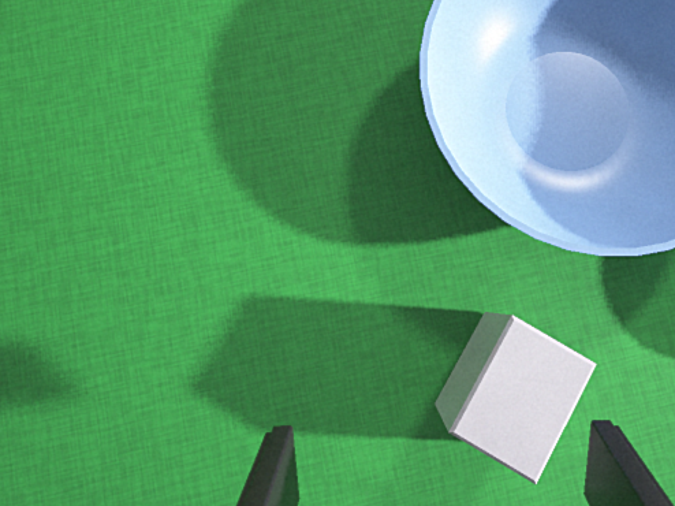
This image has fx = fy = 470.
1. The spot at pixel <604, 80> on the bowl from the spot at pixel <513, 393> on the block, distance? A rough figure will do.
16 cm.
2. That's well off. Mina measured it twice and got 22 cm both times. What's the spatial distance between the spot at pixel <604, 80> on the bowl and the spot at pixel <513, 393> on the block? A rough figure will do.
22 cm.
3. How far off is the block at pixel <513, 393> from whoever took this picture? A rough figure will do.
22 cm.
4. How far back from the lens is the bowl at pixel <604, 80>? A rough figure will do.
29 cm.
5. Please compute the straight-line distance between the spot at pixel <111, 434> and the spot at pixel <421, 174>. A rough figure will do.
25 cm.
